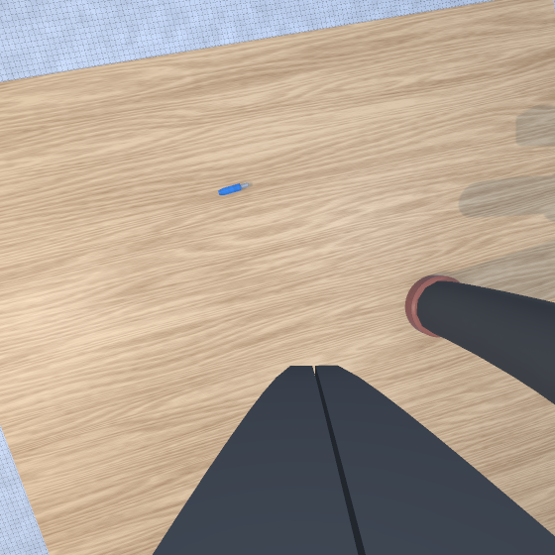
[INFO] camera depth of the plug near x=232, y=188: 37.9 centimeters
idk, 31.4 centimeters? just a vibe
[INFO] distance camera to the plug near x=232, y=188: 37.9 centimeters
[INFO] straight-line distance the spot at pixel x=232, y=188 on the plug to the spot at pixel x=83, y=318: 25.6 centimeters
